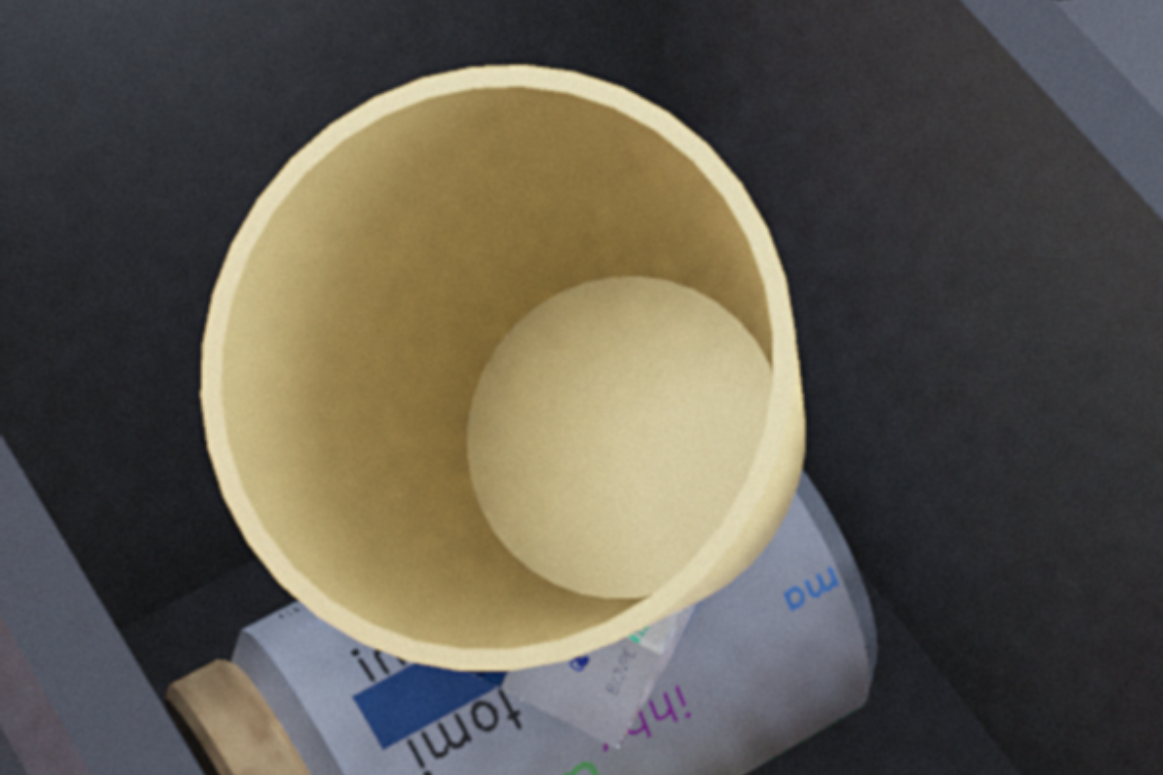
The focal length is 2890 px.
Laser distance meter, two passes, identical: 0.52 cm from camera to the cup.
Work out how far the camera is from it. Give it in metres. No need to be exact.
About 0.52 m, going by the photo. Is 0.52 cm a typo?
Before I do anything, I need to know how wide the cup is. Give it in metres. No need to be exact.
~0.09 m
